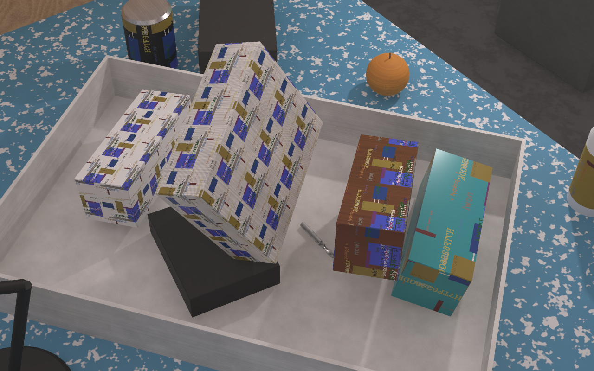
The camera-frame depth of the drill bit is 41.3 inches.
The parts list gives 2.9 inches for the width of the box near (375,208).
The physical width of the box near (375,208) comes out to 2.9 inches.
